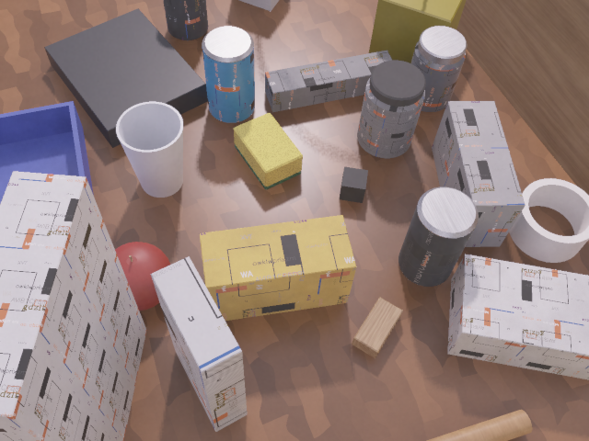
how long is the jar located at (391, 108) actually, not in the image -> 12.9 centimeters.
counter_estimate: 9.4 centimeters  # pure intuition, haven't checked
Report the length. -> 12.9 centimeters.
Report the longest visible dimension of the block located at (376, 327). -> 6.2 centimeters.
